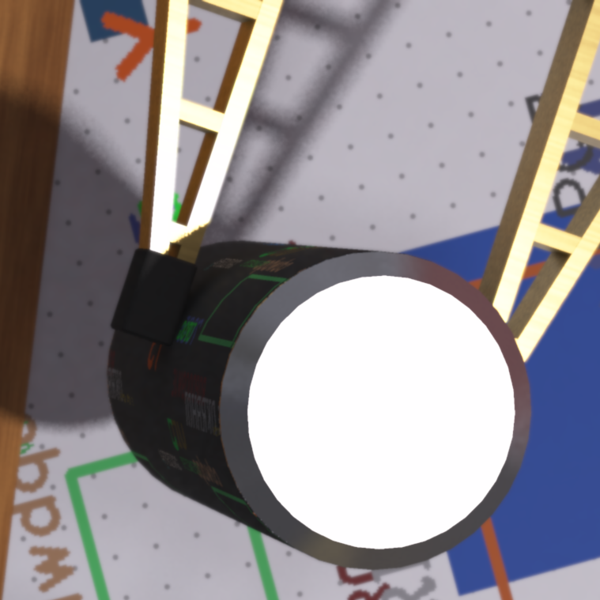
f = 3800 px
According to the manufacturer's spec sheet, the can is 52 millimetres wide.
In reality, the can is 52 millimetres wide.
